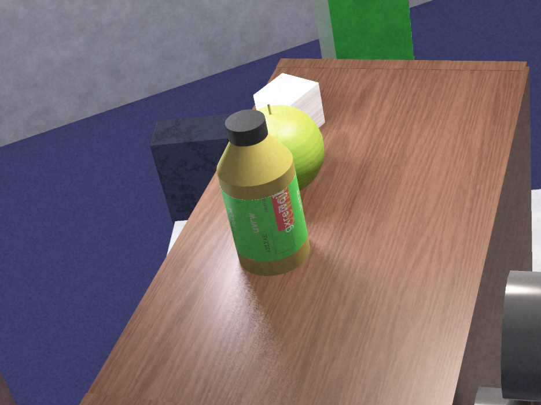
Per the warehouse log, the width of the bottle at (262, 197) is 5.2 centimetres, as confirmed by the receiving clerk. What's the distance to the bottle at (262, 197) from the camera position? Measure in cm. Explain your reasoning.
Real size ≈ 5.2 cm (your figure)
Edges: (224, 199), (298, 185)
Size in pixels = √((298 - 224)² + (199 - 185)²) = 75 px
Focal length ≈ 1030 px
Depth = focal length · real size / size in pixels = 1030 · 5.2 / 75 = 71.4 cm
